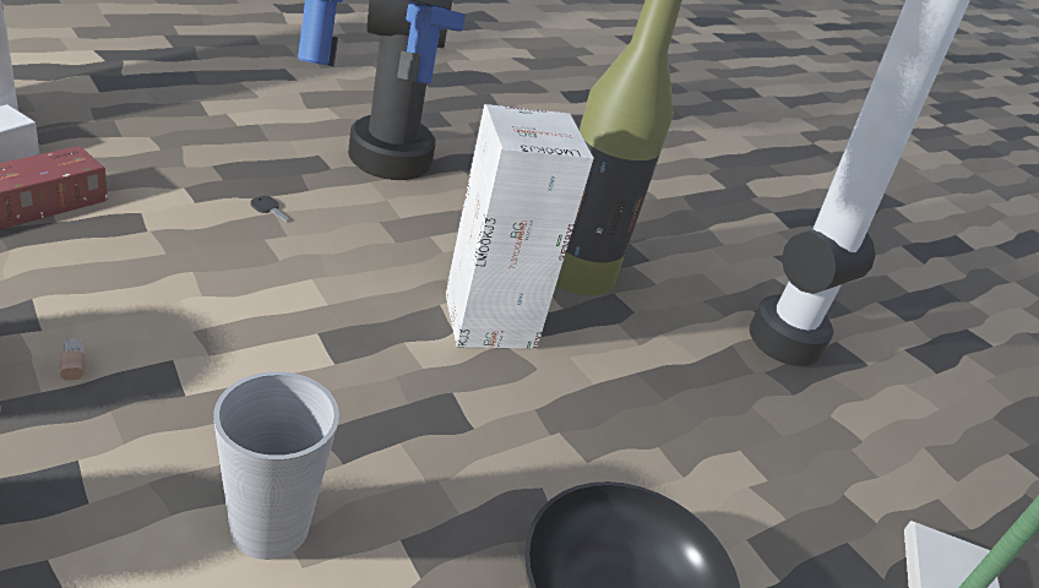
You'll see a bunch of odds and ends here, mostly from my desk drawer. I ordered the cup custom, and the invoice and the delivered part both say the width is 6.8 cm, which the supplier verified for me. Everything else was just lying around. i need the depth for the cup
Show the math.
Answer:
Real size = 6.8 cm, as given
Edges: (218, 450), (322, 478)
Apparent size = √((322 − 218)² + (478 − 450)²) = 108 px
Focal length ≈ 860 px
Depth = focal length × real size / apparent size = 860 × 6.8 / 108 = 54.1 cm
